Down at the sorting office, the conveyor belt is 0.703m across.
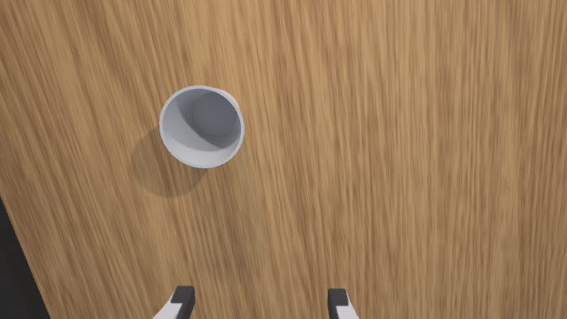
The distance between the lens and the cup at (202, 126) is 0.42m.
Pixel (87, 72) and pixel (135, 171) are 0.126m apart.
